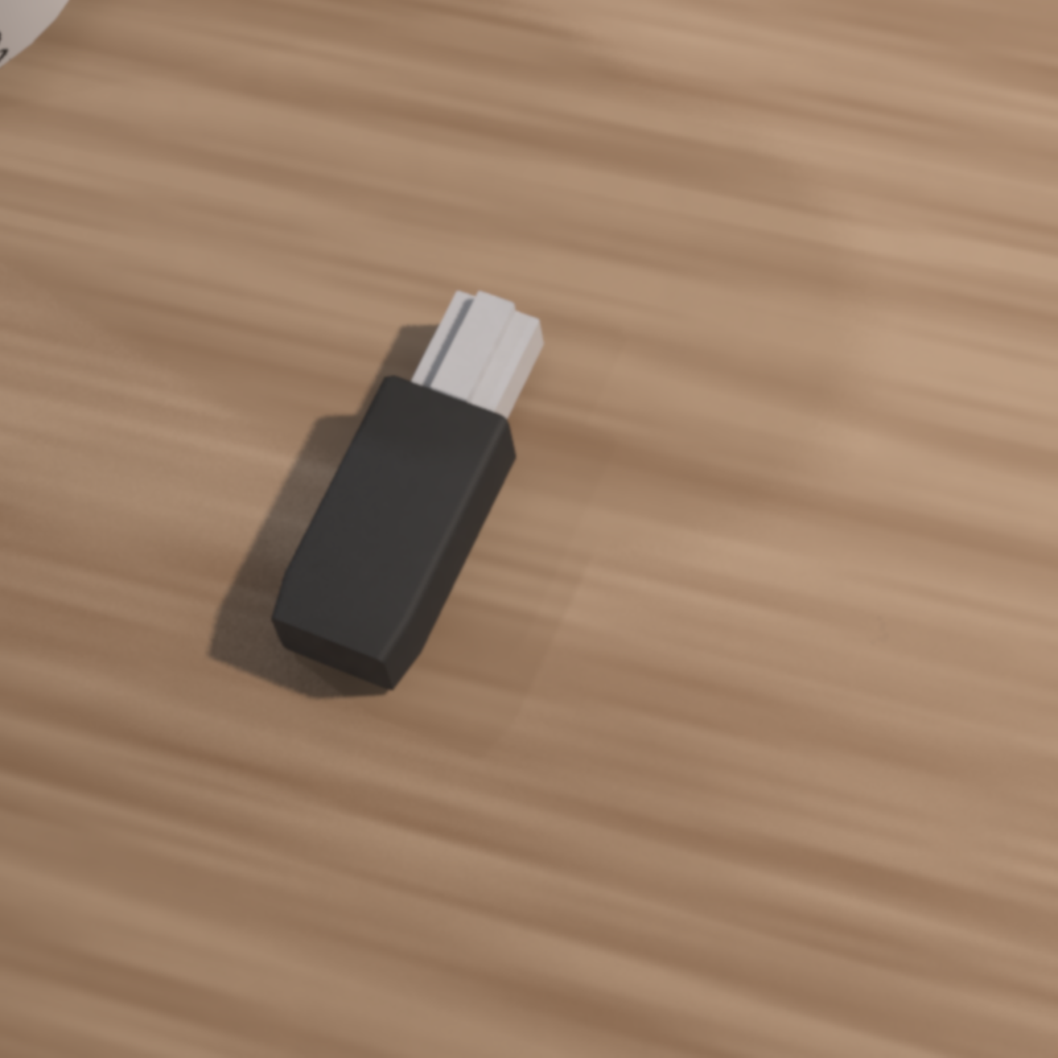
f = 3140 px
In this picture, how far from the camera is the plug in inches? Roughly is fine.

15

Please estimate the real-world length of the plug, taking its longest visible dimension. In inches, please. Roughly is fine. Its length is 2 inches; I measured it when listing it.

2

